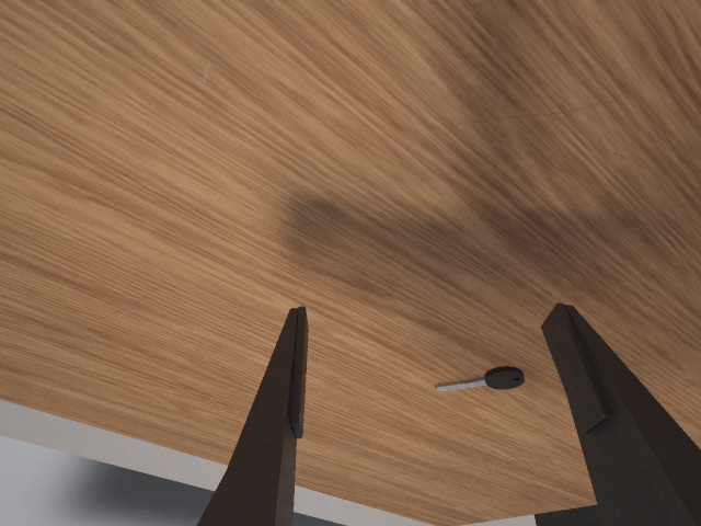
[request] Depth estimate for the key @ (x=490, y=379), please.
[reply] 236 millimetres.
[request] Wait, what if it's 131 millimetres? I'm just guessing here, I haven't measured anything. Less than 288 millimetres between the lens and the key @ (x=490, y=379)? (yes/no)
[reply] Yes.
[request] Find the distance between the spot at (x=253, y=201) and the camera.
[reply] 158 millimetres.
